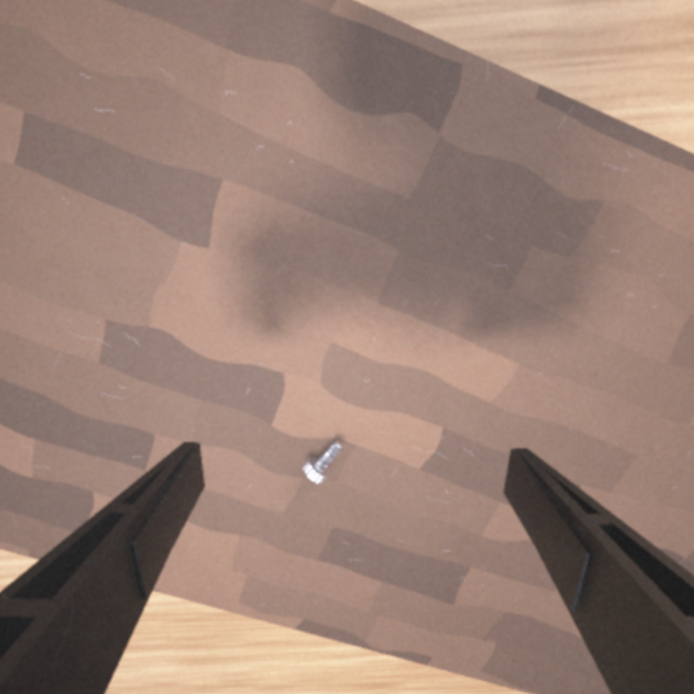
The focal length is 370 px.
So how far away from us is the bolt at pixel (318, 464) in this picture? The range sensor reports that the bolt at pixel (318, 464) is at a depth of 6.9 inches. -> 6.9 inches
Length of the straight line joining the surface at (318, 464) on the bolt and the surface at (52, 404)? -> 5.1 inches
